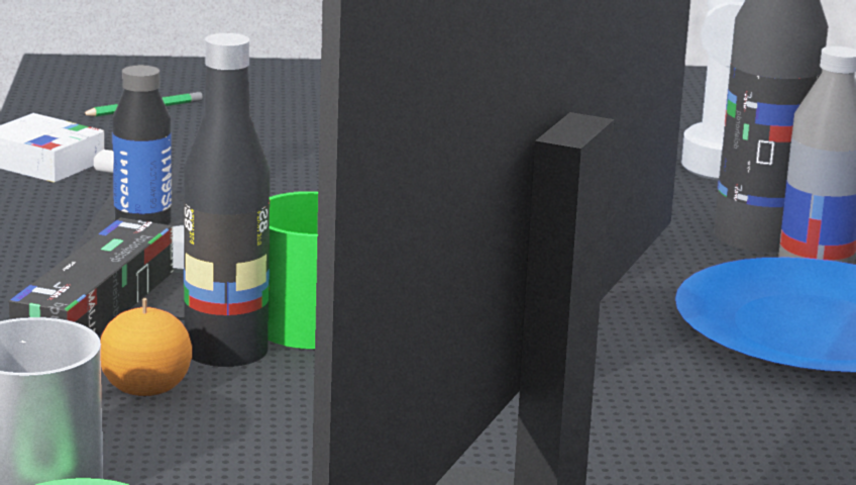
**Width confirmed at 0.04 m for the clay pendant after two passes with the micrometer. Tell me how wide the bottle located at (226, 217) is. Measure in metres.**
0.06 m.

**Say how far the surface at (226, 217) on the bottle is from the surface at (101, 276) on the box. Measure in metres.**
0.13 m.

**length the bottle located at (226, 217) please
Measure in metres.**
0.24 m.

